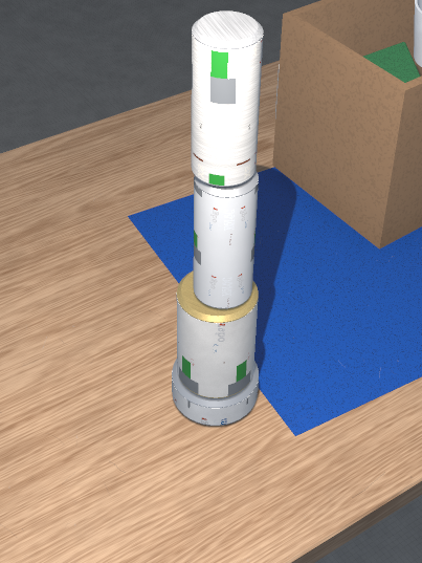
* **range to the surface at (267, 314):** 108 centimeters
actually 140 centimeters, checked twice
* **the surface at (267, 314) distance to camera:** 140 centimeters
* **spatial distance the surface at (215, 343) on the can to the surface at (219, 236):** 15 centimeters
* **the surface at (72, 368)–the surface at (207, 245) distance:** 34 centimeters
